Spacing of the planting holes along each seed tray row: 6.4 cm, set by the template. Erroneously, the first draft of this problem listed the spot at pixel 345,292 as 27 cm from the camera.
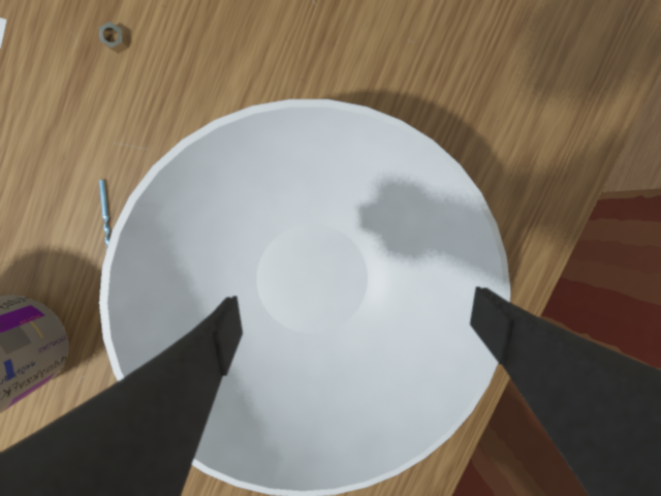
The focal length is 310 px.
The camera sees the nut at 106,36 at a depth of 18.6 cm.
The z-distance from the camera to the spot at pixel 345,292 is 21.4 cm.
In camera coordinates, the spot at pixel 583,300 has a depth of 56.8 cm.
